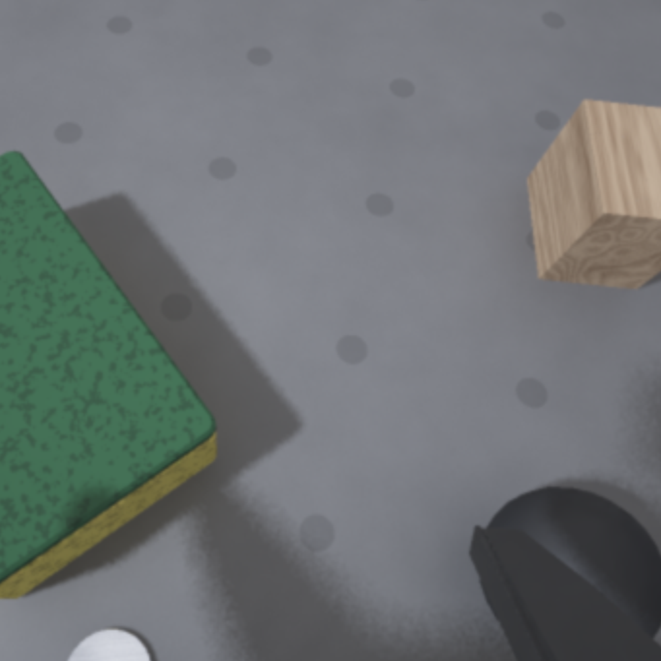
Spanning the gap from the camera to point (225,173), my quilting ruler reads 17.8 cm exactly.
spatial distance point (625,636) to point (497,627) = 8.4 cm.
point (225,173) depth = 17.8 cm.
